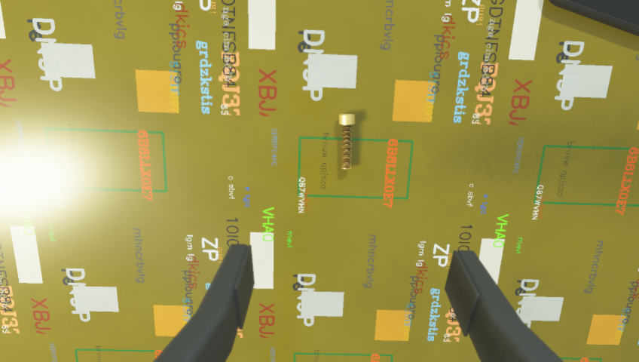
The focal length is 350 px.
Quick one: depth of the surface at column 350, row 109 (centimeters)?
20.6 centimetres.

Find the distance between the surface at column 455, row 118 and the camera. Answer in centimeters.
20.8 centimetres.

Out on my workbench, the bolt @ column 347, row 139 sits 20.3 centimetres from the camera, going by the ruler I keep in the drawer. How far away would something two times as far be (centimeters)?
40.6 centimetres.

